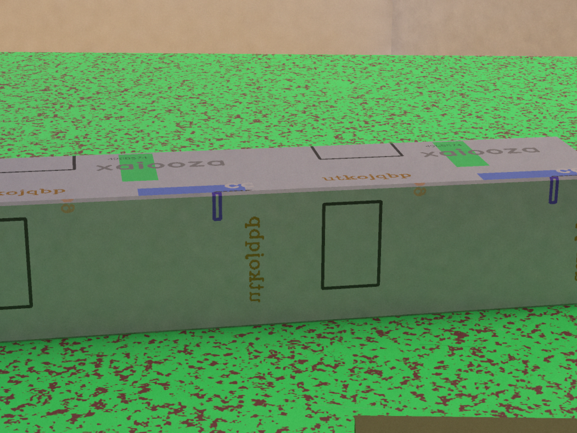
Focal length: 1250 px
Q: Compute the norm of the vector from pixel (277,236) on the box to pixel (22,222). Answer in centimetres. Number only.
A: 6.7
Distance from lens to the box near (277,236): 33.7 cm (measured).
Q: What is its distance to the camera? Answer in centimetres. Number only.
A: 33.7
